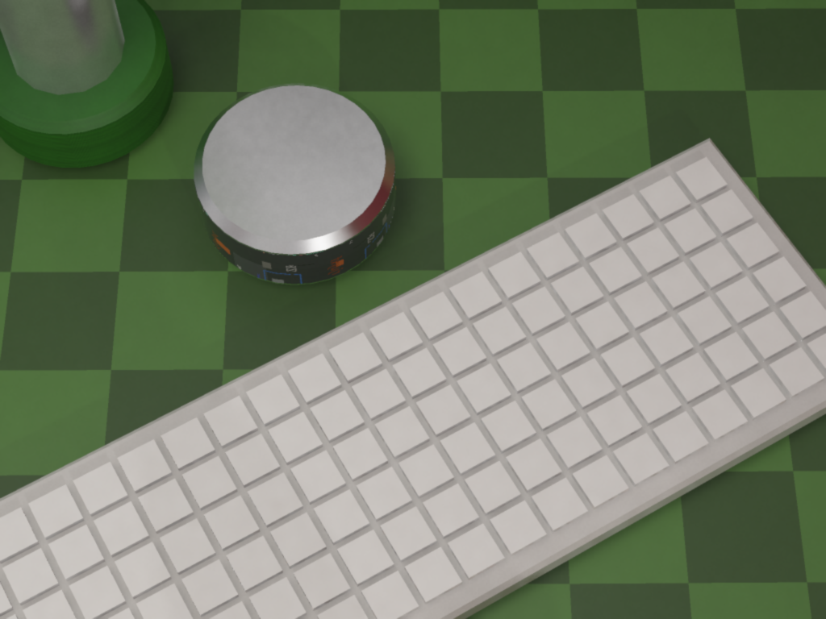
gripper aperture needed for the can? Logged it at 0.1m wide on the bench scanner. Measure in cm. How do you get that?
Actual size = 10.0 cm, as given
No estimate is needed, so the answer is 10.0 cm.
